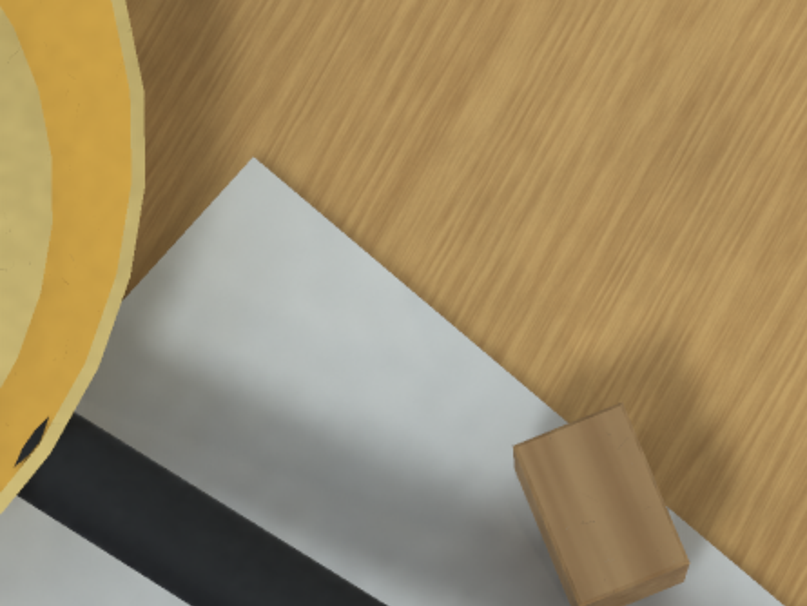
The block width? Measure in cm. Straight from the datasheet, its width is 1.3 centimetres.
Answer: 1.3
